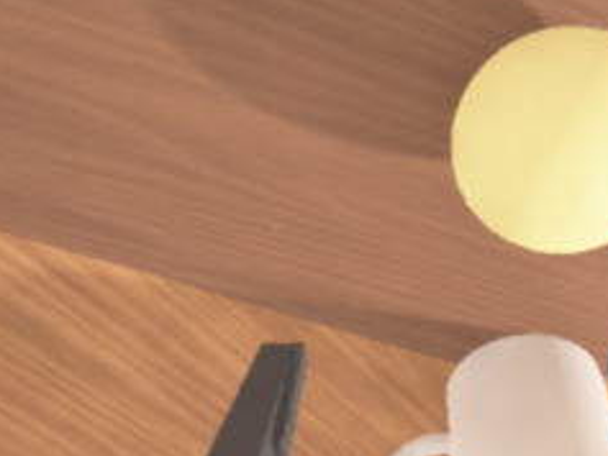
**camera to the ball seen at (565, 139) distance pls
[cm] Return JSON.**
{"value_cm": 14.6}

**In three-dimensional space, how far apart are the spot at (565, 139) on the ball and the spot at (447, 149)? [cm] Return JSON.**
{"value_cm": 7.5}

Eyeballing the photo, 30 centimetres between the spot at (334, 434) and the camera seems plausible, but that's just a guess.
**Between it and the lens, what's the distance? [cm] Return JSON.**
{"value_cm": 31.3}

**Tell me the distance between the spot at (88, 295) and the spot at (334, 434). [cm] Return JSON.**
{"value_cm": 13.8}

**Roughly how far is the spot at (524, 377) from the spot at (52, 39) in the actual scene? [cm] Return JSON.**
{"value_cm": 21.5}

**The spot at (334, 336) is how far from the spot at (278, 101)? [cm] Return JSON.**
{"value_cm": 11.2}

